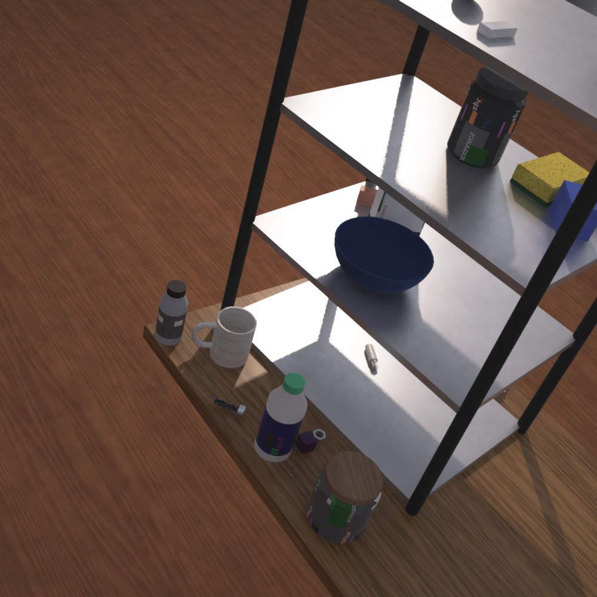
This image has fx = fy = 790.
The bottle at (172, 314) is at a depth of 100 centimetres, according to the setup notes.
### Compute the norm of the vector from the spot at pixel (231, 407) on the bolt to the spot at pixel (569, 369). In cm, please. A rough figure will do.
Approximately 144 centimetres

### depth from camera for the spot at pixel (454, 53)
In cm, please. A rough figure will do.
Approximately 371 centimetres

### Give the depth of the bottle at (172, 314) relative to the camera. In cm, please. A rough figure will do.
100 centimetres

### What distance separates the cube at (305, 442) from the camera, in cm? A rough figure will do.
Approximately 94 centimetres

